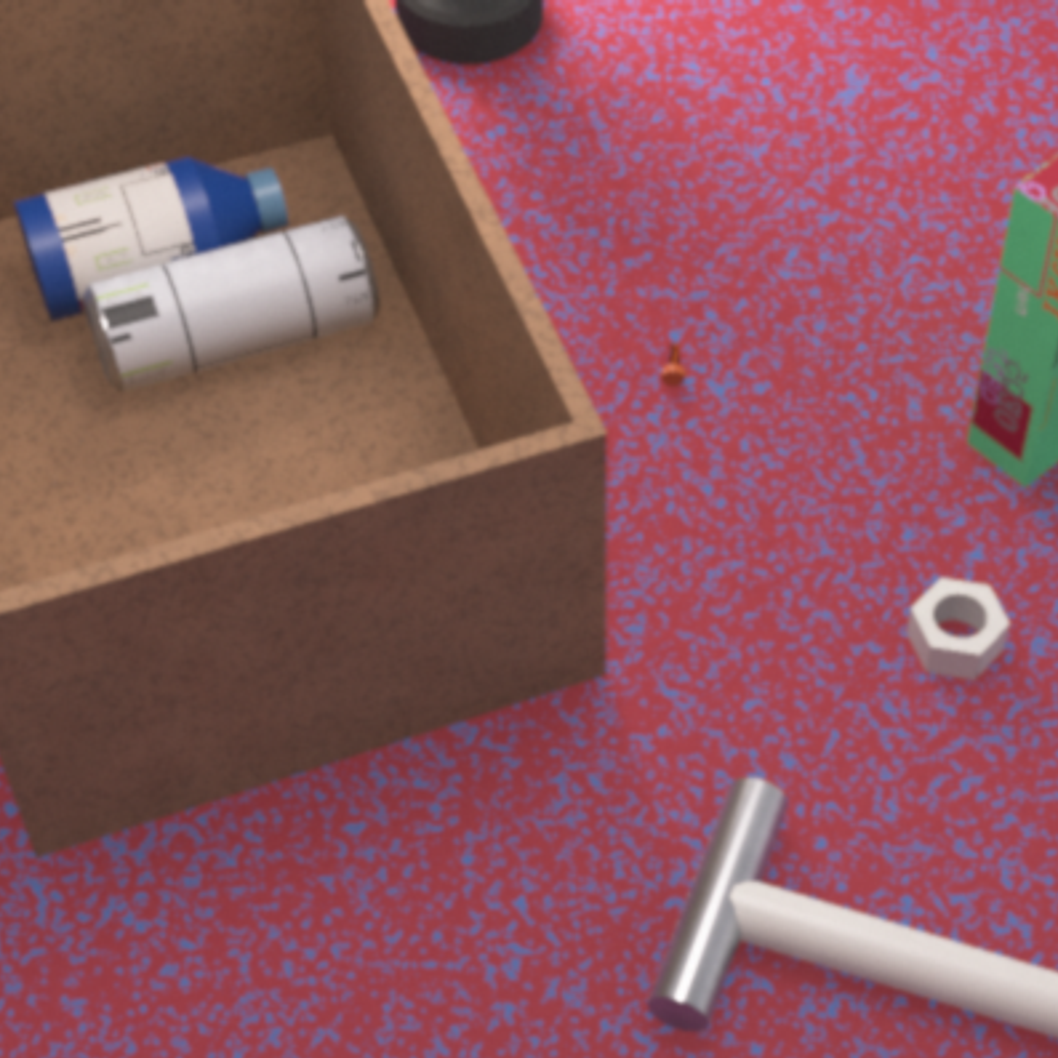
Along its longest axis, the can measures 13.5 centimetres.
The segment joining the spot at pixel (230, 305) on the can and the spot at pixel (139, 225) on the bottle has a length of 6.4 centimetres.
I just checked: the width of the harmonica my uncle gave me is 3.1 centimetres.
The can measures 5 centimetres across.
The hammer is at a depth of 101.8 centimetres.
